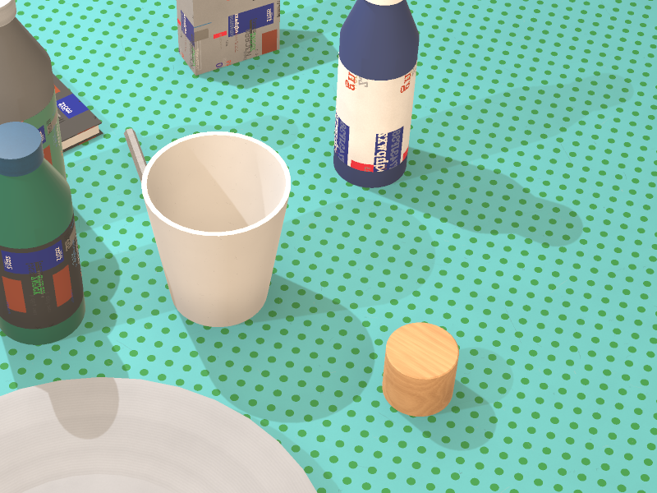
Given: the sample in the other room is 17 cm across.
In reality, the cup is 7.9 cm wide.
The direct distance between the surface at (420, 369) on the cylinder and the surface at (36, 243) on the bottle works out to 22.7 cm.
